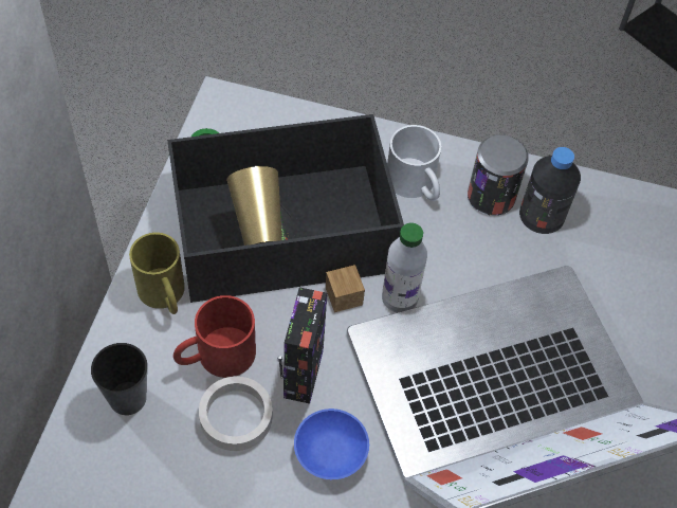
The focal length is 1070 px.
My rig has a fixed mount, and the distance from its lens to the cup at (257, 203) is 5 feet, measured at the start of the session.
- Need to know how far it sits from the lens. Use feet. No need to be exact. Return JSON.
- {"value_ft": 5}
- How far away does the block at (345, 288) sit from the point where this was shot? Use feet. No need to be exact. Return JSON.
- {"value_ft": 5}
